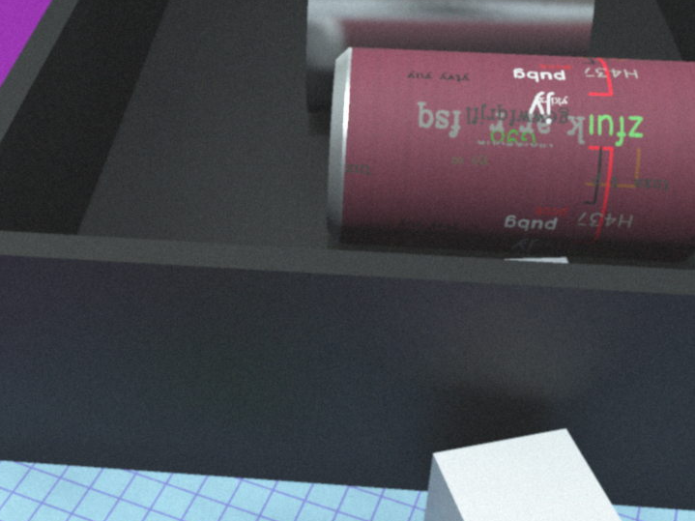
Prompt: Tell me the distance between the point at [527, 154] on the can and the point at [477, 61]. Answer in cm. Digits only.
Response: 3.7

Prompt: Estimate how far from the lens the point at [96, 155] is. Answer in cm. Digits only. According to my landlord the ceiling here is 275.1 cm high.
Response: 38.8

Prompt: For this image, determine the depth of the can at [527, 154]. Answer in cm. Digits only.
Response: 32.5

